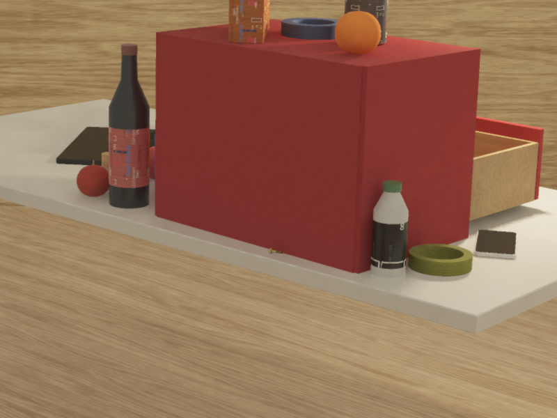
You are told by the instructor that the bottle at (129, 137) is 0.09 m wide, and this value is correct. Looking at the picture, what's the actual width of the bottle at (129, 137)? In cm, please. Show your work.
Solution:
Actual span ≈ 9.0 cm, as given
Answer: 9.0 cm
